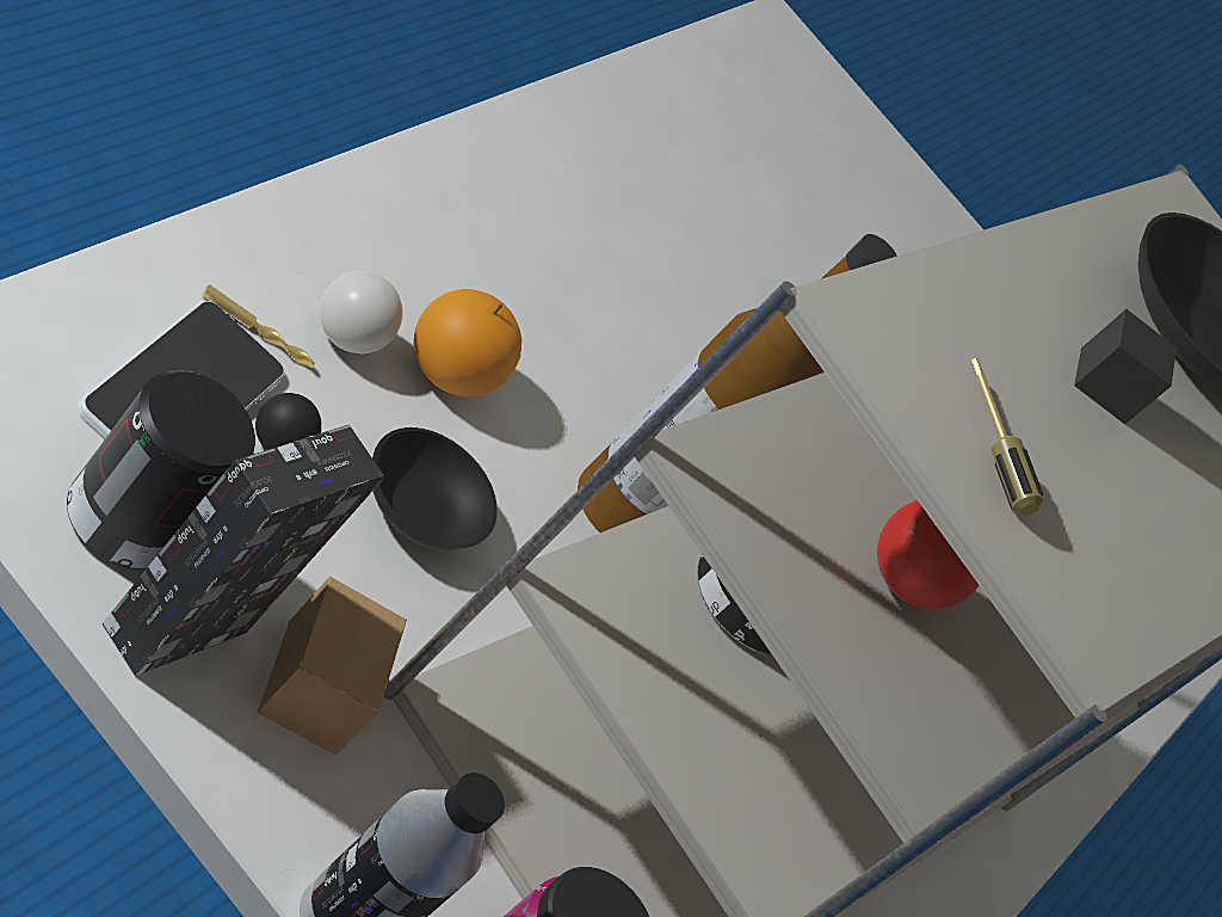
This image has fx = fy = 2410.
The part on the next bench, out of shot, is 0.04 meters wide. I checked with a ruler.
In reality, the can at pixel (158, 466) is 0.07 meters wide.
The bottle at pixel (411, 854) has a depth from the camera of 1.3 meters.
